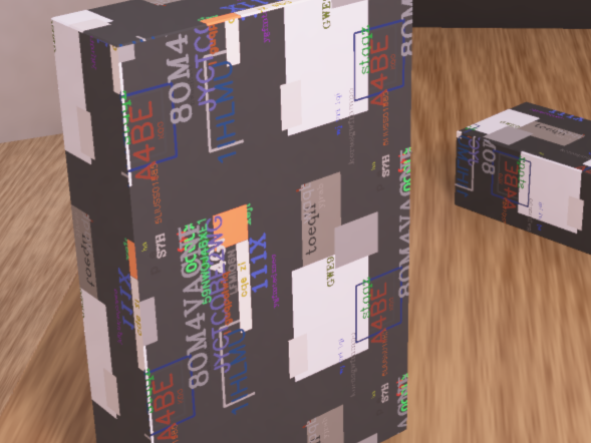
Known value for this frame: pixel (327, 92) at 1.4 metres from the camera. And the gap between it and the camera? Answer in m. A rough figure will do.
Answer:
According to the information above, 1.4 metres.
